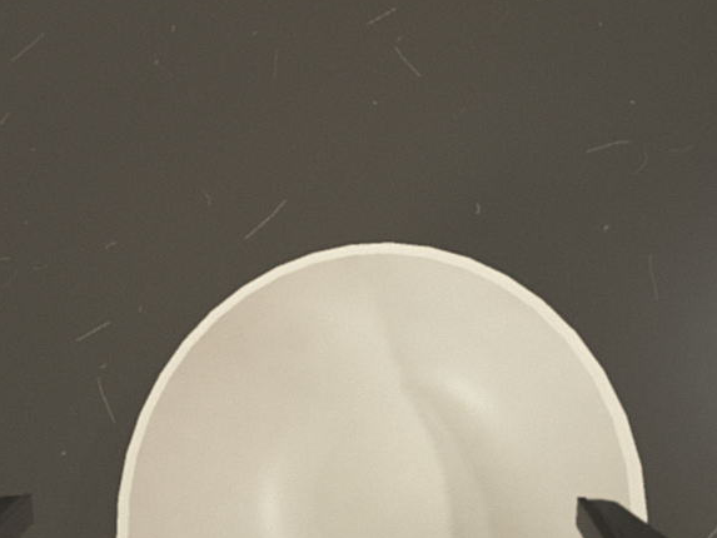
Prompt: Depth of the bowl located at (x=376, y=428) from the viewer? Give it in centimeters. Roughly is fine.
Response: 21cm

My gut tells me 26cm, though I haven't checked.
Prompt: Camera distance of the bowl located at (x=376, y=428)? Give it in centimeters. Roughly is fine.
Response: 21cm

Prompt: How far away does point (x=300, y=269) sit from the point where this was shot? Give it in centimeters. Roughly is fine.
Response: 18cm

